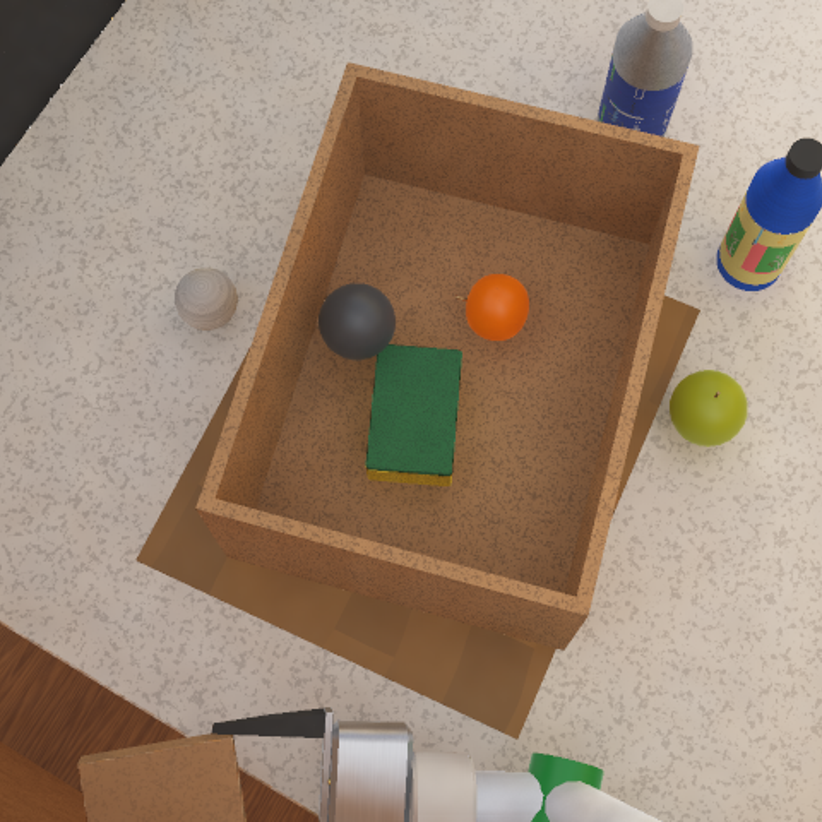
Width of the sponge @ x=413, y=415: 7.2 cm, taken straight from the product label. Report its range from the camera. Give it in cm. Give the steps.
Real size = 7.2 cm (given)
Edge pixels: (372, 411), (455, 418)
Apparent size = √((455 − 372)² + (418 − 411)²) = 83 px
Focal length ≈ 1320 px
Depth = focal length × real size / apparent size = 1320 × 7.2 / 83 = 114.5 cm
